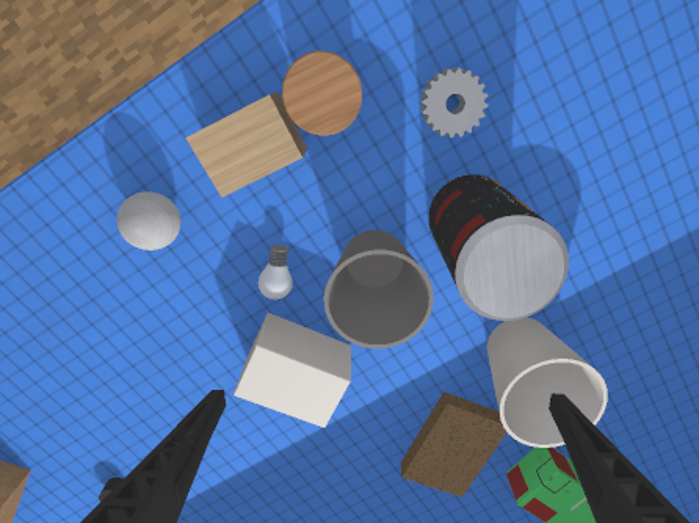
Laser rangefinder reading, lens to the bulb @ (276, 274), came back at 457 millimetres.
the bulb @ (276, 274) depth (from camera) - 457 millimetres
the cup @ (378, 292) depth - 477 millimetres
